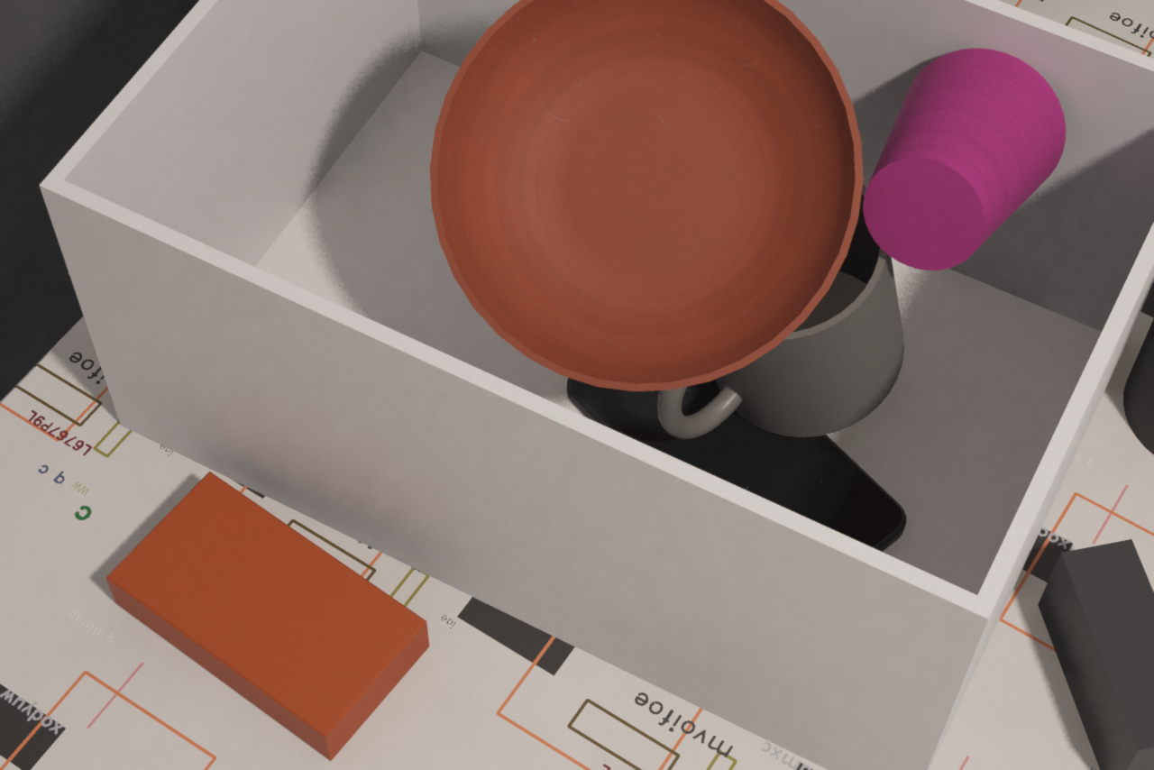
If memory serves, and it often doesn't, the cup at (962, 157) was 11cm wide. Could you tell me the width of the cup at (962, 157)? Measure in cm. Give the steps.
Depth ~ 80.0 cm
Endpoints: (902, 103), (1012, 213)
Apparent size = sqrt((1012 - 902)**2 + (213 - 103)**2) = 156 px
Focal length ~ 2020 px
True size = depth * apparent size / focal length = 80.0 * 156 / 2020 = 6.2 cm
